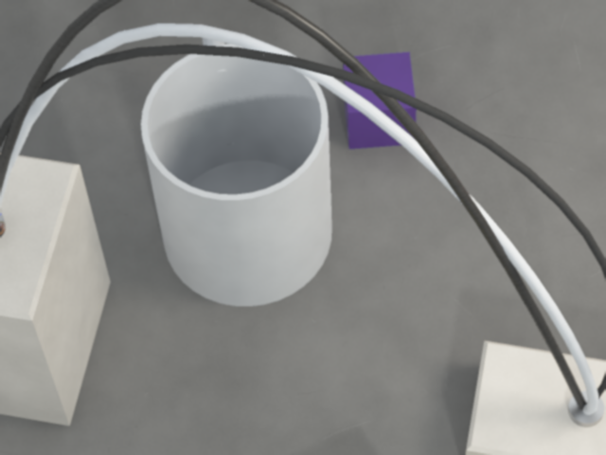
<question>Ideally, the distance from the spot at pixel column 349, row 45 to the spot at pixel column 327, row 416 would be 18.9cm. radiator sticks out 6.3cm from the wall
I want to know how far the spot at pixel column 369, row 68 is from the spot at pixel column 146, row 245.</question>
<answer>The segment joining the spot at pixel column 369, row 68 and the spot at pixel column 146, row 245 has a length of 15.4cm.</answer>
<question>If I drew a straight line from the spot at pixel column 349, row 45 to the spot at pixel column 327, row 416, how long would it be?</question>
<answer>Taking depth into account, the spot at pixel column 349, row 45 and the spot at pixel column 327, row 416 are 23cm apart.</answer>
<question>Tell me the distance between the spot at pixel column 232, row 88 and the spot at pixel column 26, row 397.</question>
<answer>The vector from the spot at pixel column 232, row 88 to the spot at pixel column 26, row 397 has a length of 18.8cm.</answer>
